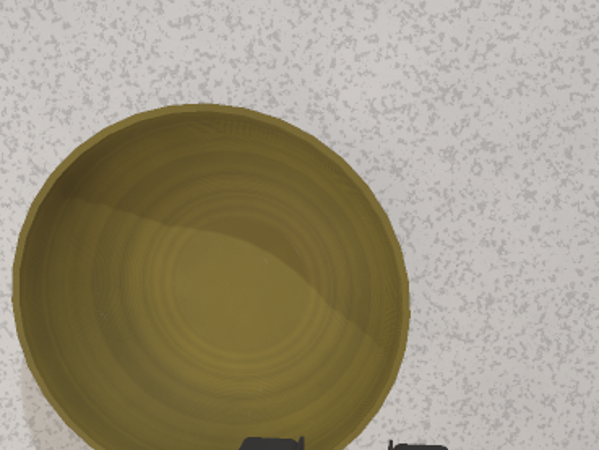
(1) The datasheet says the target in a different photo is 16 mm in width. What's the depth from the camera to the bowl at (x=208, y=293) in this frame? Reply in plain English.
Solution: The bowl at (x=208, y=293) sits about 287 mm away.
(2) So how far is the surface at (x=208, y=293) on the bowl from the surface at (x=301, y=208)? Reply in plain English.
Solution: My estimate is 63 mm.
